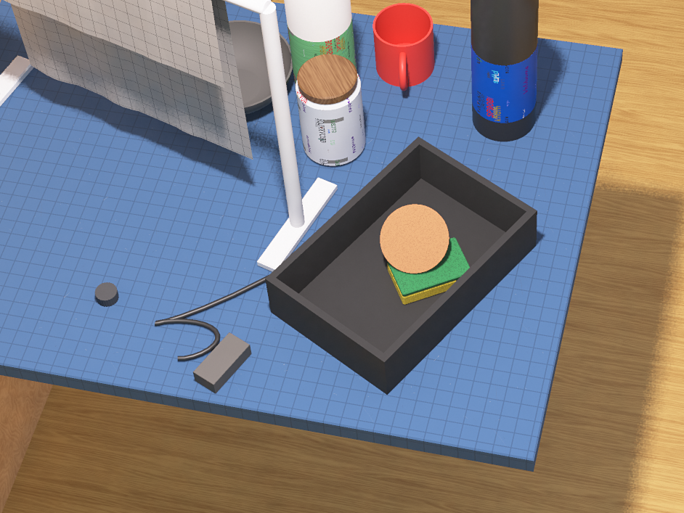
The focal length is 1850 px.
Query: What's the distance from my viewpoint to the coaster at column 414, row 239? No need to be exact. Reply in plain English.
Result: 2.4 metres or so.
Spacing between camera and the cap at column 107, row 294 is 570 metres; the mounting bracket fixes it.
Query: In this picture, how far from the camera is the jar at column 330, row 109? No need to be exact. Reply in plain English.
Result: 2.4 metres, roughly.
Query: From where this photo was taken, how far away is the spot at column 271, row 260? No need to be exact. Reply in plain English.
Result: Roughly 2.4 metres from the viewpoint.
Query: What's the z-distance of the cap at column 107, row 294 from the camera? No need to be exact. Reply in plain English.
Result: About 2.4 metres, going by the photo. Is 570 metres a typo?
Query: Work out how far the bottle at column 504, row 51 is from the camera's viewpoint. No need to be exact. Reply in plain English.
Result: About 2.4 metres.
